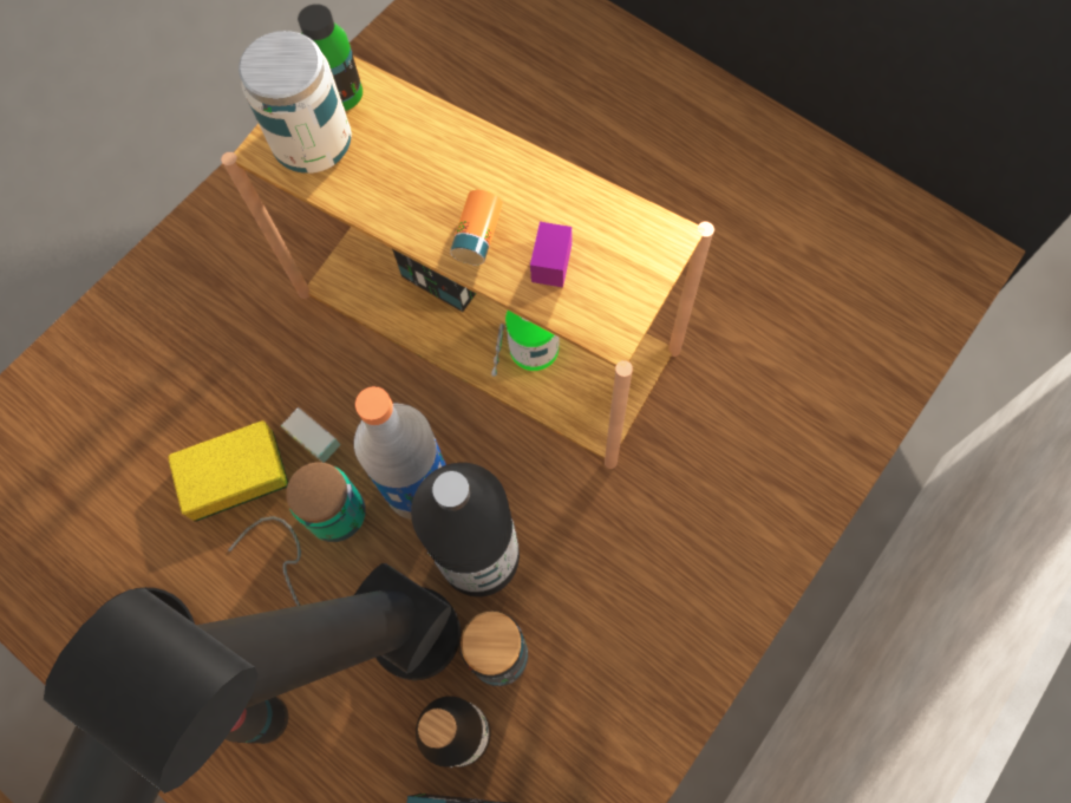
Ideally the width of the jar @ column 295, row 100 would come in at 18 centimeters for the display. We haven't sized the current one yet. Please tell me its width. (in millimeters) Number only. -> 76
